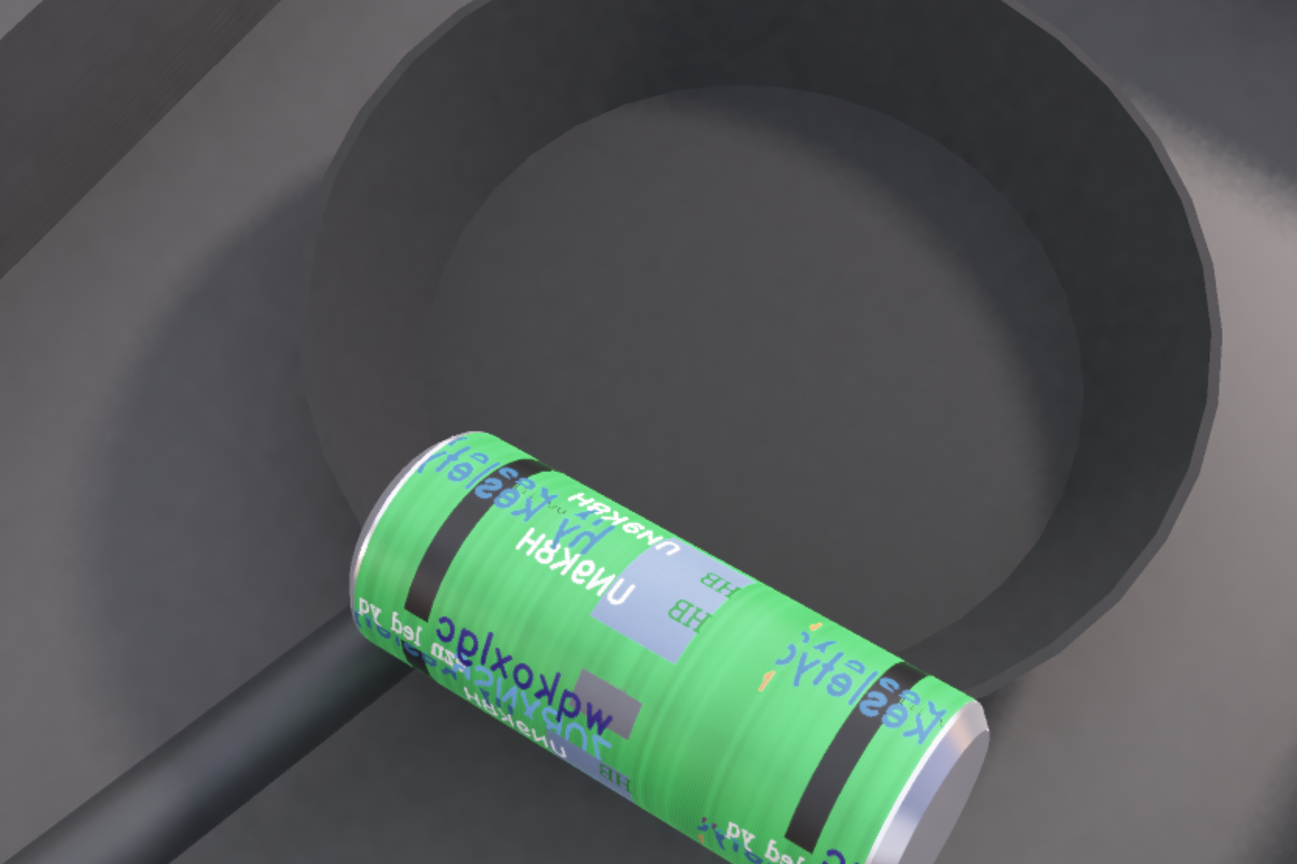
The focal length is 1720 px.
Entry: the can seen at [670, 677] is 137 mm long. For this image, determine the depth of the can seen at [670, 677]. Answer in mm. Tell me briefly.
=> Depth: 338 mm.
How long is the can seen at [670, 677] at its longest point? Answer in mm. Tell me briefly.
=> 137 mm.
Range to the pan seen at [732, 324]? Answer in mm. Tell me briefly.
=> Depth: 488 mm.
